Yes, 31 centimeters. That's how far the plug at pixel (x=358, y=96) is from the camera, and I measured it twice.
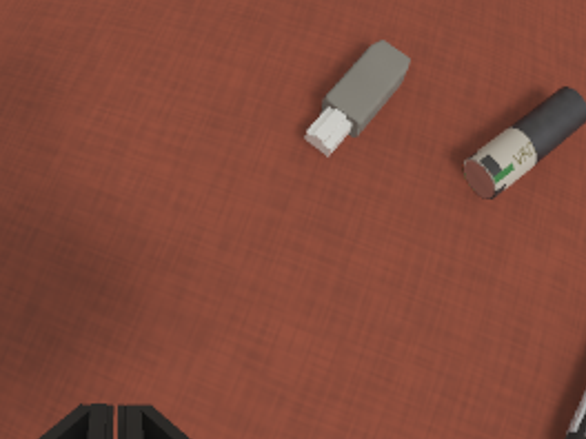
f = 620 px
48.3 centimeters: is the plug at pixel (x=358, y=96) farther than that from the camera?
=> Nope.
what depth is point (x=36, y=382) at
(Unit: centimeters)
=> It's 26.3 centimeters away.
